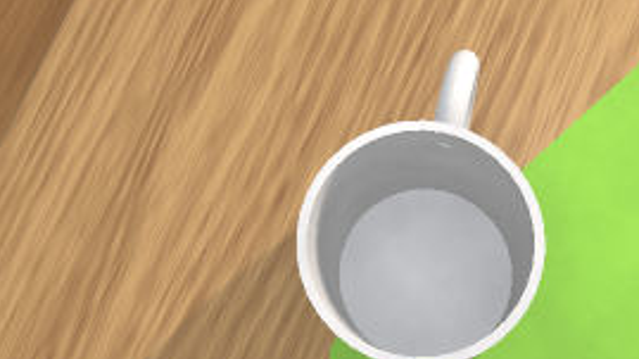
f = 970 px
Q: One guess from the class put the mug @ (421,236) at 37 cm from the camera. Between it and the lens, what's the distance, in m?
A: 0.38 metres
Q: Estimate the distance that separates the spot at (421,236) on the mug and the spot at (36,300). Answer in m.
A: 0.158 metres
